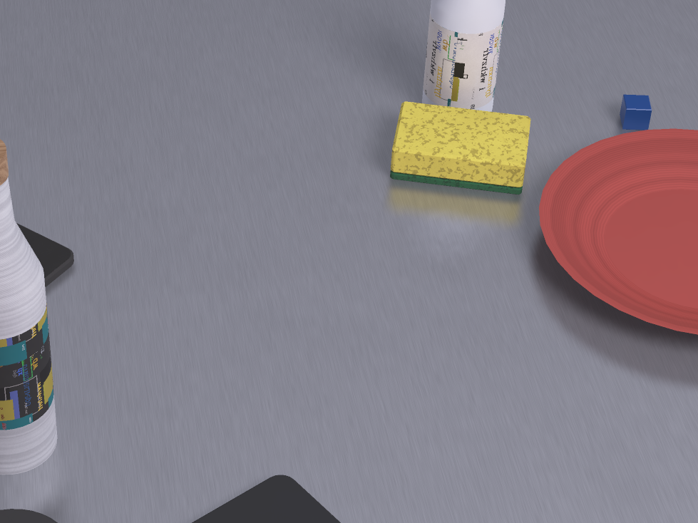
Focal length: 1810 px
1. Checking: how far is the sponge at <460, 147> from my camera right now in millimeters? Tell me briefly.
1363 mm from the camera.
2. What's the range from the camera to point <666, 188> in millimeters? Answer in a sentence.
It's about 1378 mm away.
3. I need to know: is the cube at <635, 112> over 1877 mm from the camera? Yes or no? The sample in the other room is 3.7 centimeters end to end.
no
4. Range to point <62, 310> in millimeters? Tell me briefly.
1246 mm from the camera.
